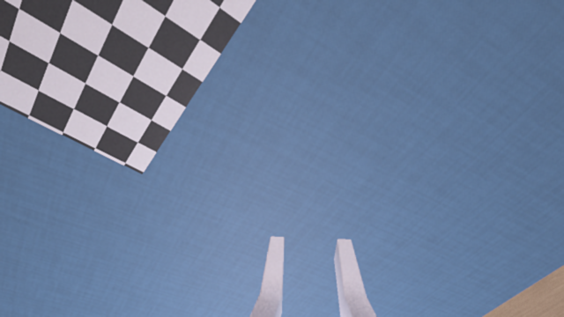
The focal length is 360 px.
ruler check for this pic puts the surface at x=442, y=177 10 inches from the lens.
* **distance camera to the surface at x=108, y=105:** 9 inches.
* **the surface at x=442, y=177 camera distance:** 10 inches.
